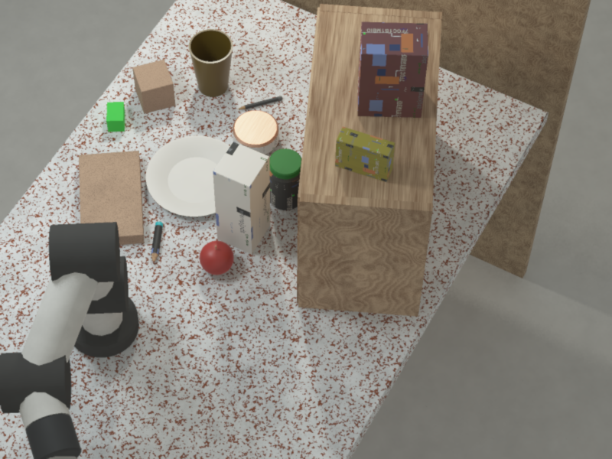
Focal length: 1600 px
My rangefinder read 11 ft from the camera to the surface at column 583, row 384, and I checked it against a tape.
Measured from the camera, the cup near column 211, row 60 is 9.6 ft away.
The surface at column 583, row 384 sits 11 ft from the camera.
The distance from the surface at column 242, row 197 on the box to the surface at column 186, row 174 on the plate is 0.8 ft.
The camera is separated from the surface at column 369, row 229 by 8.1 ft.
